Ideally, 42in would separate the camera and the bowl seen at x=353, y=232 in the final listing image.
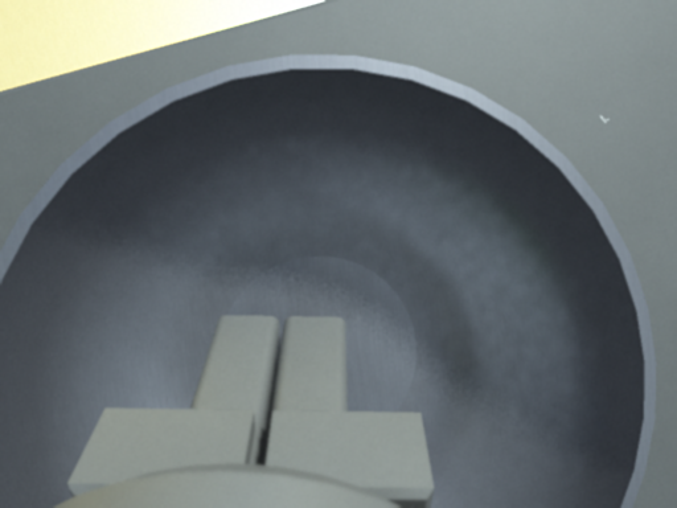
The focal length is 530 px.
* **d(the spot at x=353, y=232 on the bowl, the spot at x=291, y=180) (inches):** 1.1
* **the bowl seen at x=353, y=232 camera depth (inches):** 6.7
